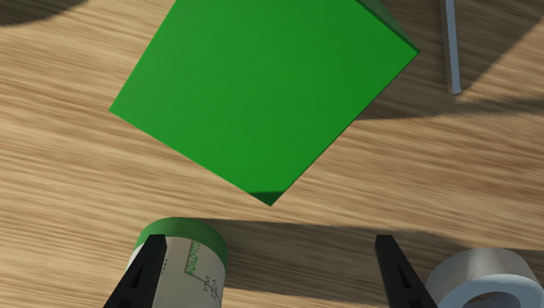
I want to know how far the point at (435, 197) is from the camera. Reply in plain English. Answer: Close to 221mm.
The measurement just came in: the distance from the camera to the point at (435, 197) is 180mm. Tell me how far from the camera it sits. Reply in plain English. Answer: From what you told me, 180mm.
